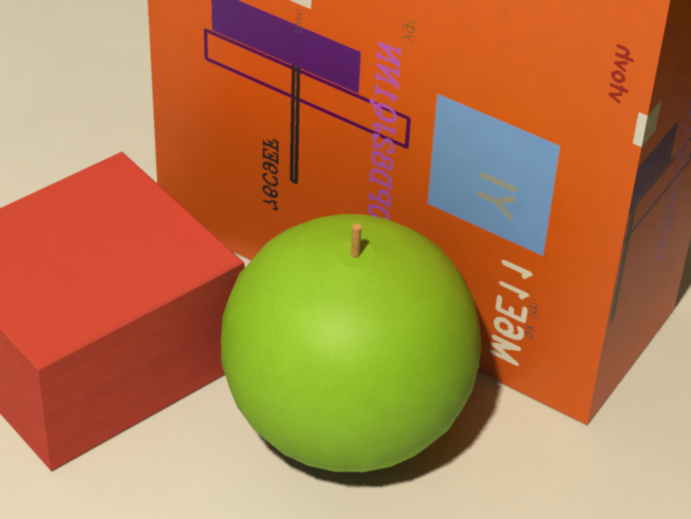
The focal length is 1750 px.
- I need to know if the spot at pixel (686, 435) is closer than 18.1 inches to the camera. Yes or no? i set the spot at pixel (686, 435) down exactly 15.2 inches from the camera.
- yes
